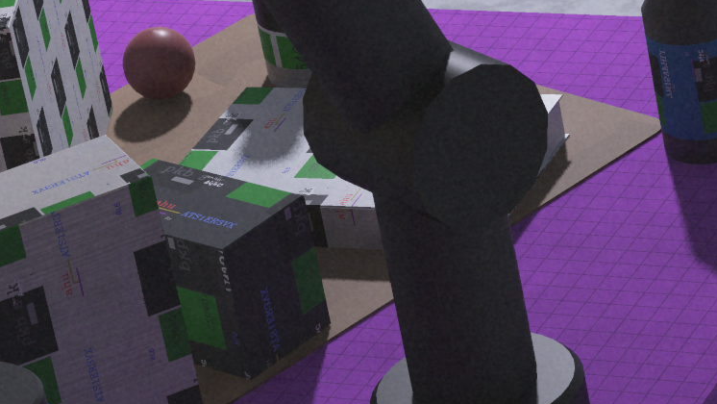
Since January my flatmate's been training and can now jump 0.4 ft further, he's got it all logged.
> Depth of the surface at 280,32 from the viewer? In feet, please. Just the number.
8.6
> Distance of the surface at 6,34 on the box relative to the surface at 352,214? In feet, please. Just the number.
0.7
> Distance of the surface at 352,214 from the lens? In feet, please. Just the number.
8
